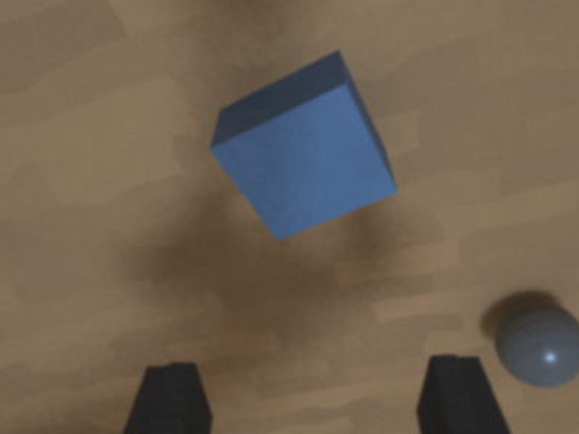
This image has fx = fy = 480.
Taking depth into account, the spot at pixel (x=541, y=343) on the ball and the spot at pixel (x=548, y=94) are 11.3 cm apart.
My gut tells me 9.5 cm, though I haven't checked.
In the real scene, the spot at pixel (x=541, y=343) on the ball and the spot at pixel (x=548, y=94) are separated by 11.3 cm, point to point.
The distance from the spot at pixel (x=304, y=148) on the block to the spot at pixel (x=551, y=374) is 16.1 cm.
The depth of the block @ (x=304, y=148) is 15.6 cm.
